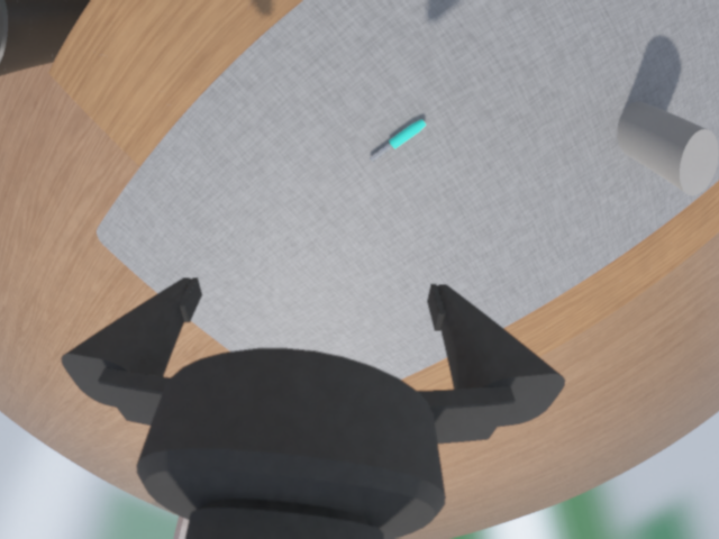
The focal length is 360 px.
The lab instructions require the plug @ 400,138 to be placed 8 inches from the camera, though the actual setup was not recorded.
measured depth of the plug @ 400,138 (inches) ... 8.8
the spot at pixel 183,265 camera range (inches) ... 11.3
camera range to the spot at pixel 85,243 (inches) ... 41.2
